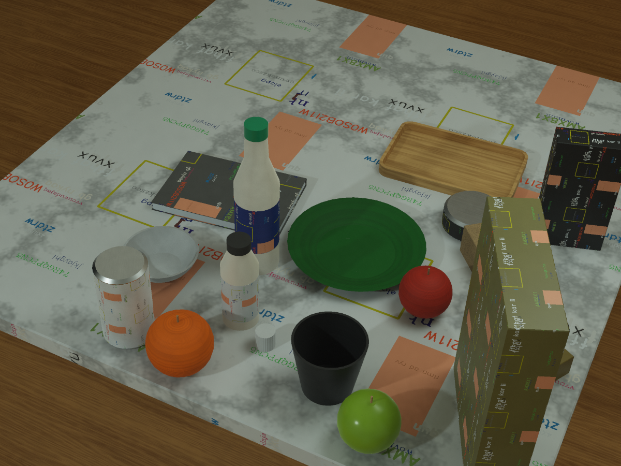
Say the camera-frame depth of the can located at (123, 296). 116 cm.
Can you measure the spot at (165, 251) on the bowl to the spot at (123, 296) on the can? 20.2 cm.
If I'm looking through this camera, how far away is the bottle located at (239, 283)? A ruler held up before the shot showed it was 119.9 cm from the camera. 119.9 cm.
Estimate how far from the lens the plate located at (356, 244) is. 137.9 cm.
